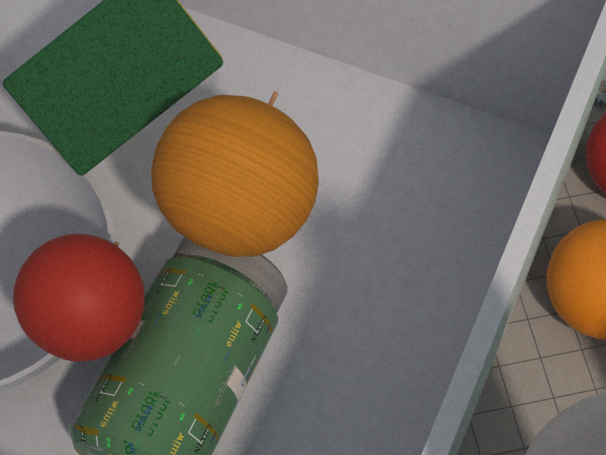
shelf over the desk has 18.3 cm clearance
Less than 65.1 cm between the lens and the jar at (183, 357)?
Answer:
Yes.
